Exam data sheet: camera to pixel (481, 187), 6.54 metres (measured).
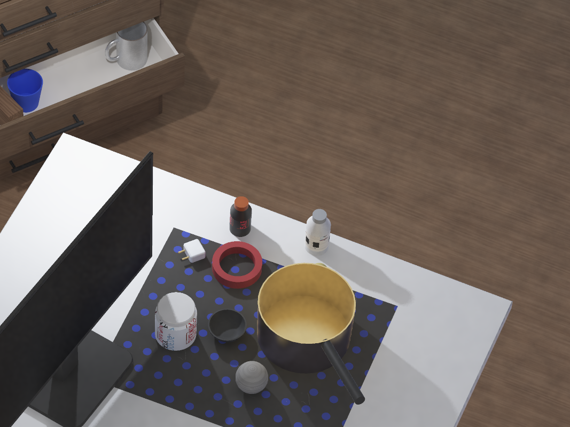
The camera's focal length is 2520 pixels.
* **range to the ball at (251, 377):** 5.08 metres
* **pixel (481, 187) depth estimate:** 6.54 metres
